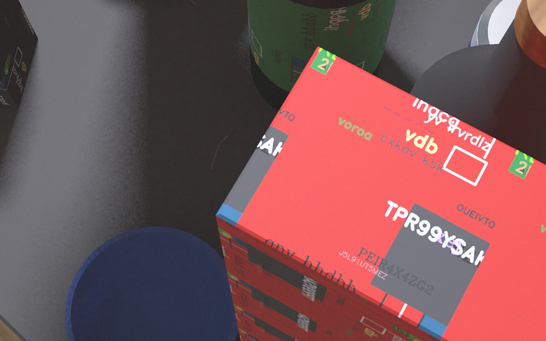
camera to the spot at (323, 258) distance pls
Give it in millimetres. 258 millimeters.
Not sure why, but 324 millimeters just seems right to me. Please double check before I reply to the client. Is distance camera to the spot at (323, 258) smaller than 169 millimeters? No.
